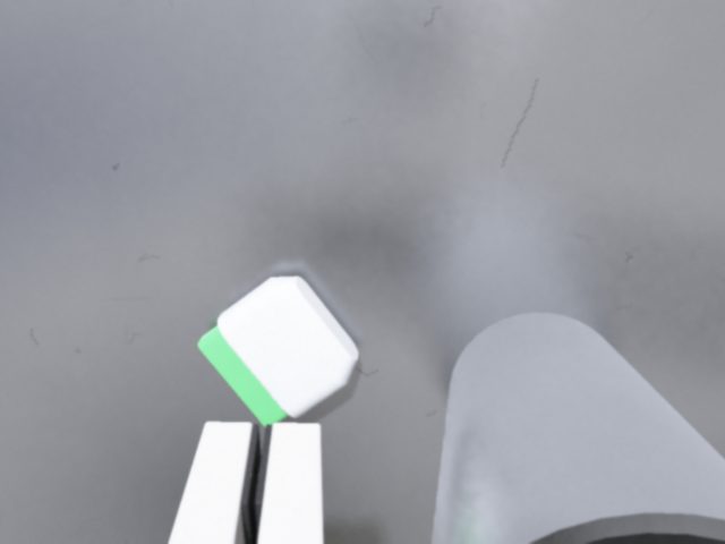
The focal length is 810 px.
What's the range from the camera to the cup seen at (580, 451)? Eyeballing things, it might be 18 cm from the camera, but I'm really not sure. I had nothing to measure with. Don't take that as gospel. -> ~12.7 cm
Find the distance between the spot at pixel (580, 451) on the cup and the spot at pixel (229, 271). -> ~11.5 cm
